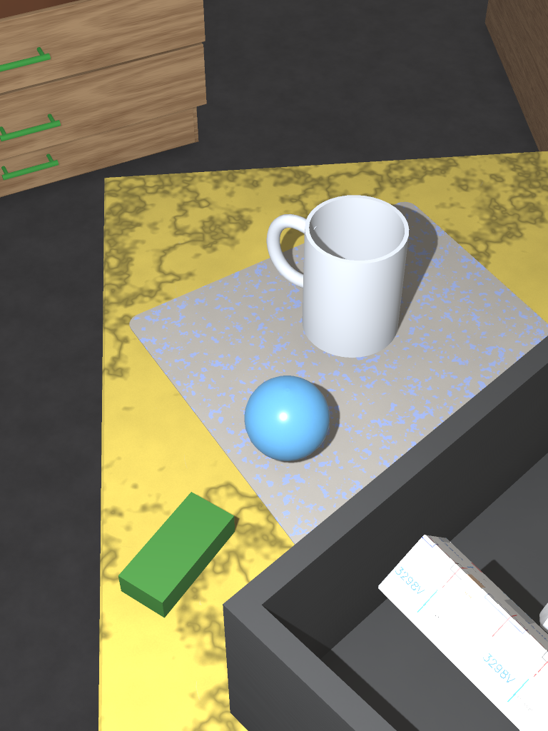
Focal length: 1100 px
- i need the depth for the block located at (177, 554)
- about 0.674 m
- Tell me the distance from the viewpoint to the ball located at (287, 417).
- about 0.703 m
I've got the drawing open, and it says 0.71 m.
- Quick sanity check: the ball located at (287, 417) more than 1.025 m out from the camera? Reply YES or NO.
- NO
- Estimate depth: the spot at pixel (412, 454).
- about 0.603 m
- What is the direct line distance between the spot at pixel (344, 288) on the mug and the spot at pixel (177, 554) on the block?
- about 0.218 m
